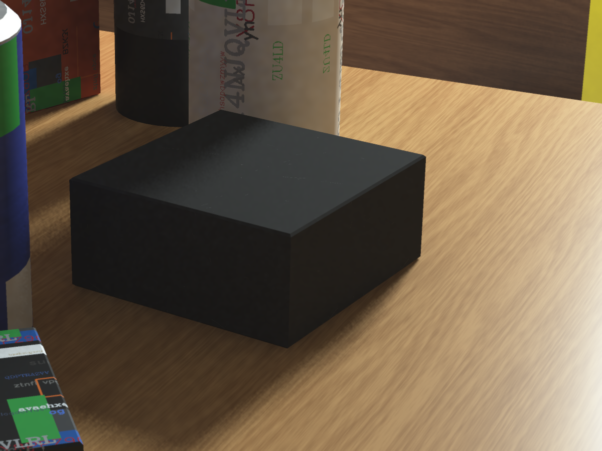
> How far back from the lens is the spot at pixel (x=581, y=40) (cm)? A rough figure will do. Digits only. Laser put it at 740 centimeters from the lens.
740
